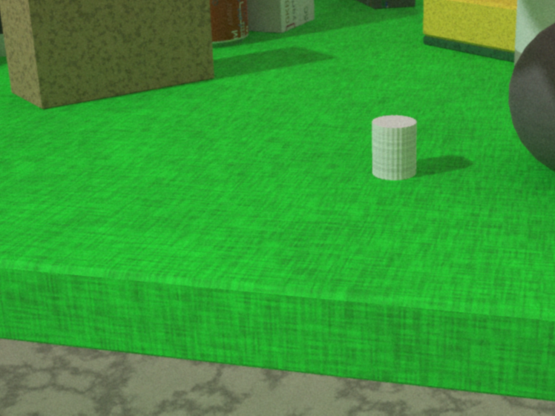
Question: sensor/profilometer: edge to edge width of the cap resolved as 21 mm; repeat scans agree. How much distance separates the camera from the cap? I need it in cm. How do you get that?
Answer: Actual span = 2.1 cm (from the question)
Edges: (372, 147), (415, 147)
Span in pixels = 415 - 372 = 43 px
Focal length ≈ 860 px
Distance from the camera = focal length · actual span / span in pixels = 860 · 2.1 / 43 = 42.0 cm
